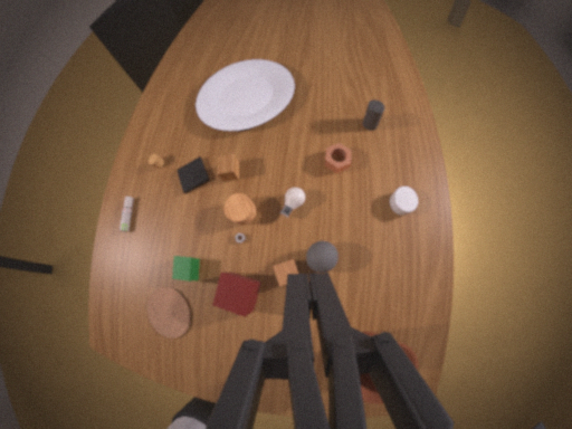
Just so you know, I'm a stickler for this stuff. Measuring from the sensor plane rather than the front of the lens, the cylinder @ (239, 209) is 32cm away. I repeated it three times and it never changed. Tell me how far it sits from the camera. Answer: 32cm
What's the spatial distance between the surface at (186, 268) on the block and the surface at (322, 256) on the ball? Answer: ~19.2cm
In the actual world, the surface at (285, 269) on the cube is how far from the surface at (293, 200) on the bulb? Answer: ~9.5cm
